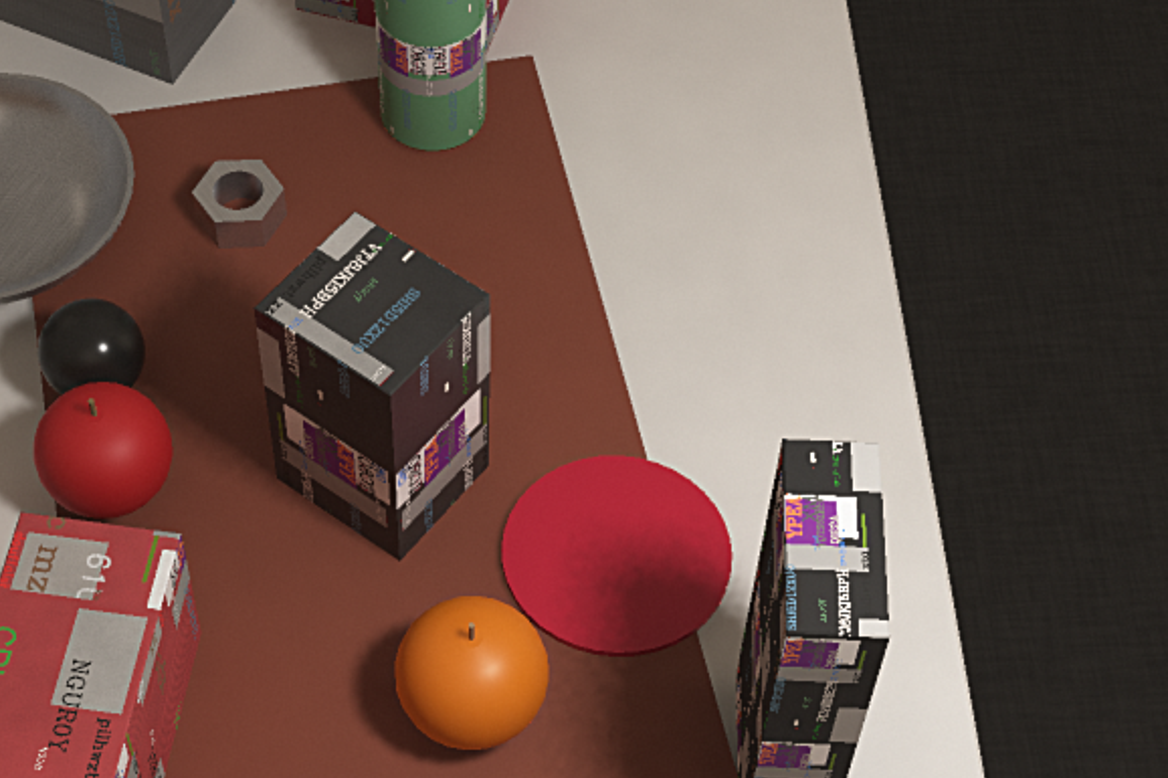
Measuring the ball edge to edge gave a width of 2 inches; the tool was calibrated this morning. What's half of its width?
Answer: 1 inch.
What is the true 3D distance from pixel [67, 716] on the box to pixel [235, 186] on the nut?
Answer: ~14.8 inches.
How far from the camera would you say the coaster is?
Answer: ~44.1 inches.
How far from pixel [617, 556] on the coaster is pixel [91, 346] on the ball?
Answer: ~11 inches.
